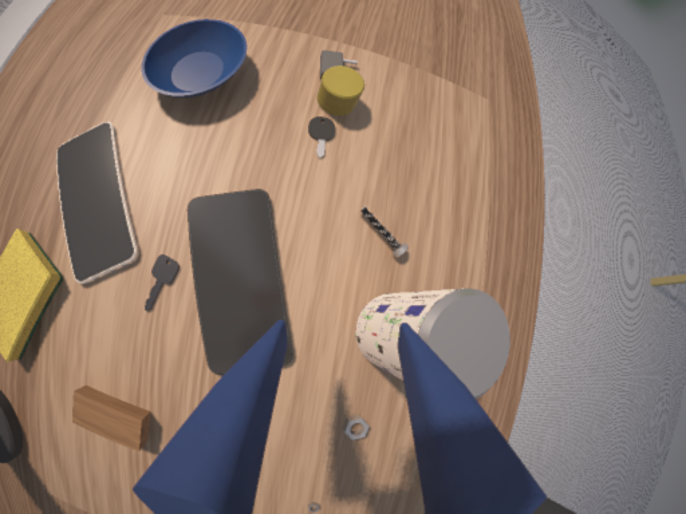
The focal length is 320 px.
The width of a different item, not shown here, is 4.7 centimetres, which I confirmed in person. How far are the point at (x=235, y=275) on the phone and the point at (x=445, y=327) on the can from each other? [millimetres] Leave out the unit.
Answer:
166
